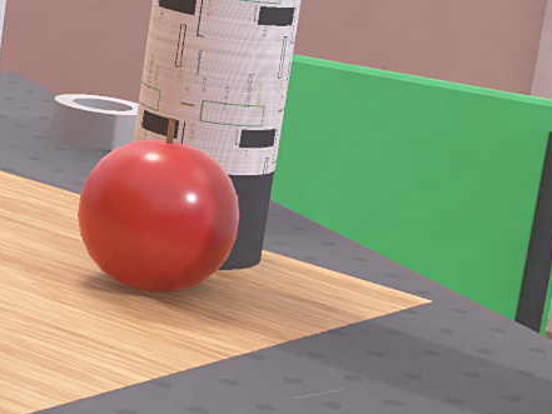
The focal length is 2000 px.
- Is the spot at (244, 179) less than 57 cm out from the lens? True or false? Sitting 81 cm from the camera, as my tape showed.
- False
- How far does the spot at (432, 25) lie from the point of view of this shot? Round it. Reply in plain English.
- 442 cm from the camera.
